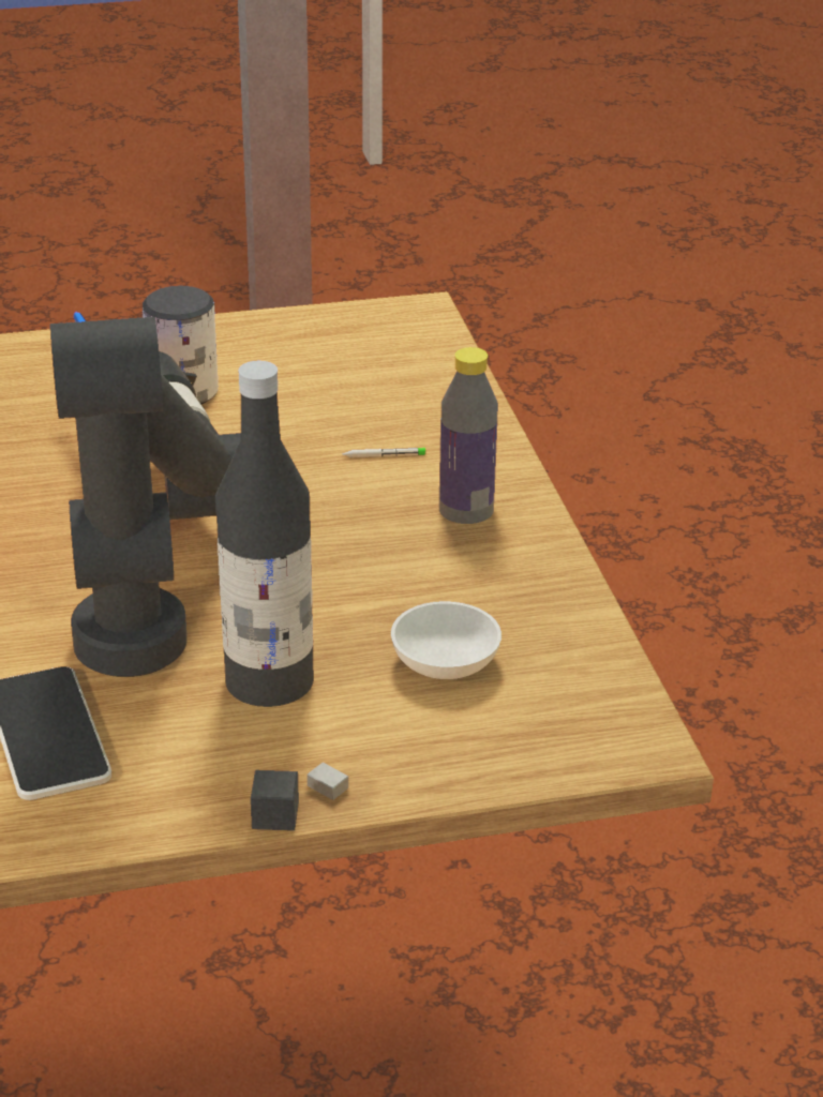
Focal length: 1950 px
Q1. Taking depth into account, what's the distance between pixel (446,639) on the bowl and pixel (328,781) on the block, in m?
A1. 0.22

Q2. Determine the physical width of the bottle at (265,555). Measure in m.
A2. 0.07

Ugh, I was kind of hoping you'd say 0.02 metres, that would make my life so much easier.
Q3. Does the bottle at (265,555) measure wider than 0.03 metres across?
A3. yes

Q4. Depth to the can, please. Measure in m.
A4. 2.01

